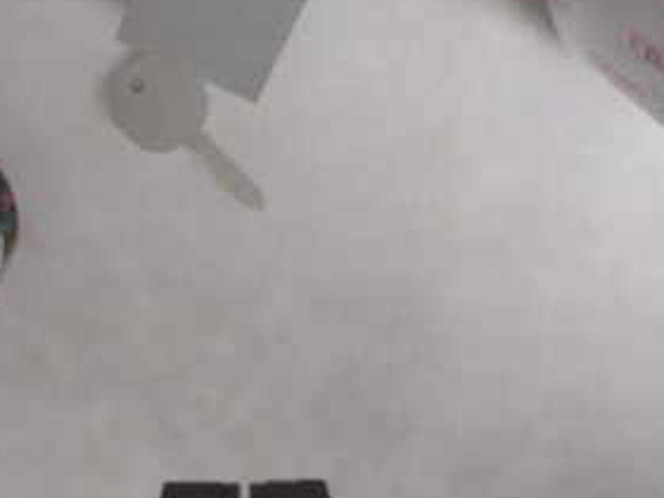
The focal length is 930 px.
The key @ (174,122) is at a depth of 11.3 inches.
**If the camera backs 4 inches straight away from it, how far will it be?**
15.3 inches

